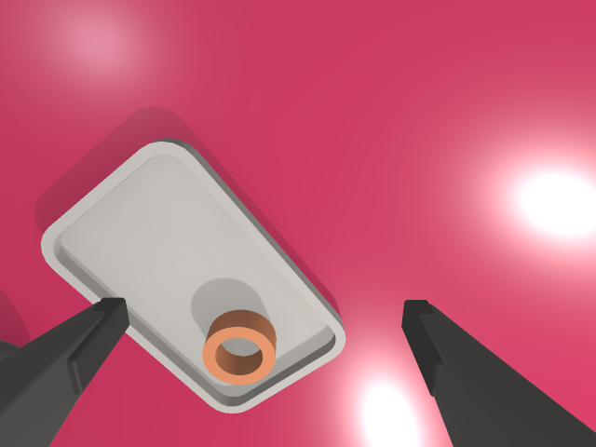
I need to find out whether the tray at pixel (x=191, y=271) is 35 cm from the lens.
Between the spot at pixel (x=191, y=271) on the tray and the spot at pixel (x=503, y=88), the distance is 22 cm.
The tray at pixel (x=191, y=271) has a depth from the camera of 25 cm.
